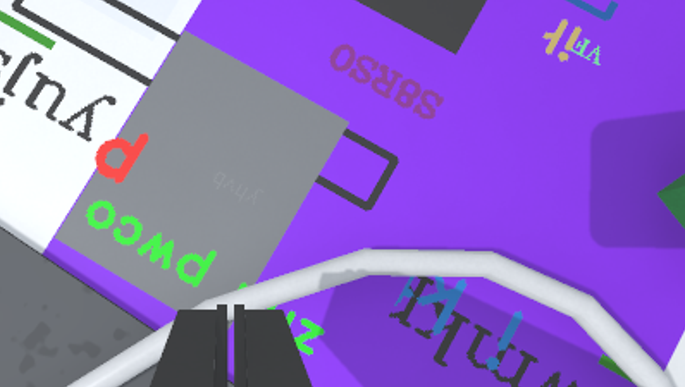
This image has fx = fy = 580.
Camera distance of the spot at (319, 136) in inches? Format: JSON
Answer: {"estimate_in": 5.2}
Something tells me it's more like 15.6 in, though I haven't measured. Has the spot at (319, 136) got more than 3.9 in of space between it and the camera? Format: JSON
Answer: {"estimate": true}
